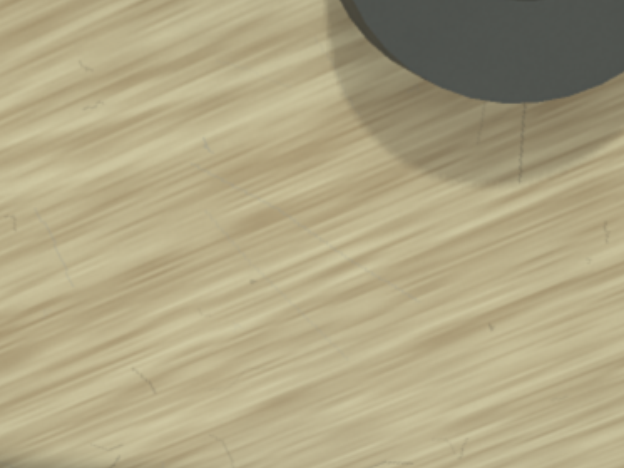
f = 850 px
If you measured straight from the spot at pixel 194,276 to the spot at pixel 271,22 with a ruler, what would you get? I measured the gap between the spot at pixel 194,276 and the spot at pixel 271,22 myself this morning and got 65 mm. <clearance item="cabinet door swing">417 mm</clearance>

65 mm

